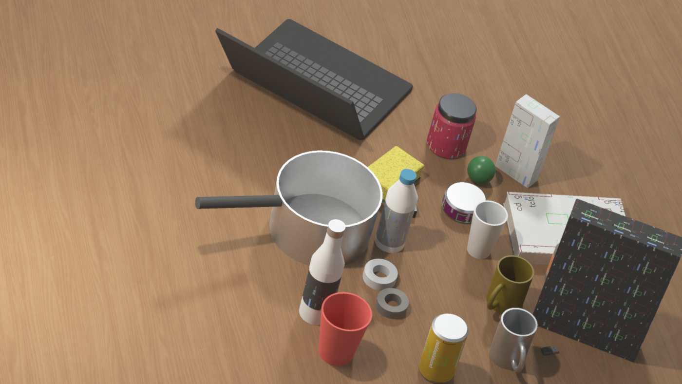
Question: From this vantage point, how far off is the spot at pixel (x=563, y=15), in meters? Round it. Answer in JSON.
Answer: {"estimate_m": 4.1}

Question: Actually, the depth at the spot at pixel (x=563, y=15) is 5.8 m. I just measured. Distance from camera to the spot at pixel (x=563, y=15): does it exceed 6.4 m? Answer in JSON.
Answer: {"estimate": false}

